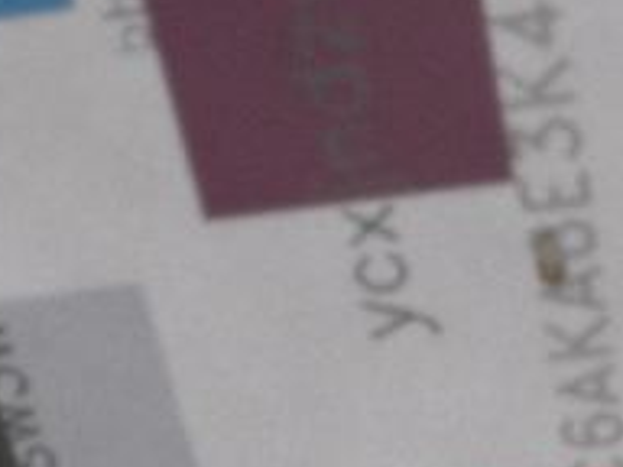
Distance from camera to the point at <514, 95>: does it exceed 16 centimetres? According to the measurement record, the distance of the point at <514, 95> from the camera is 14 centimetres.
No.
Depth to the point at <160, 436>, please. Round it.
~16 centimetres.
